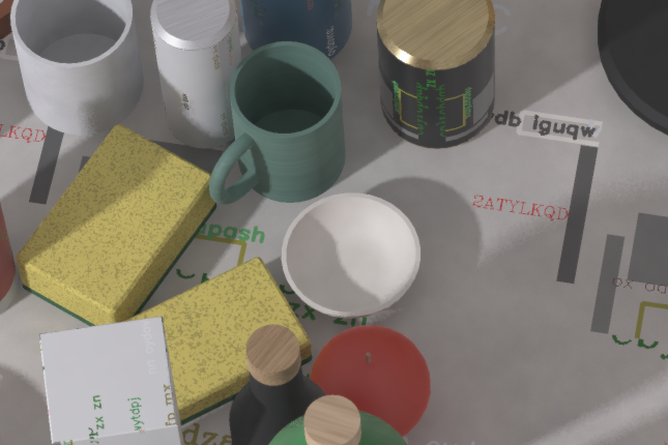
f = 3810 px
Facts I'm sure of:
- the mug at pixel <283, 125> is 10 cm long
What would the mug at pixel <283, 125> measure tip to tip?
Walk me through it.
Actual size = 10.0 cm (from the question)
There's nothing to calculate: the length is 10.0 cm.
